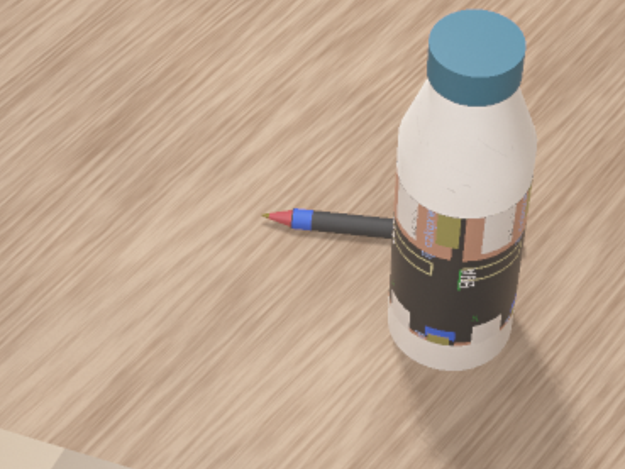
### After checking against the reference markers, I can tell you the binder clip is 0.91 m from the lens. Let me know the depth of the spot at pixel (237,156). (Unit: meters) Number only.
0.727

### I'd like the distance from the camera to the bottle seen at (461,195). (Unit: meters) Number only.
0.588

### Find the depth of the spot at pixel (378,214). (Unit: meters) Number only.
0.708

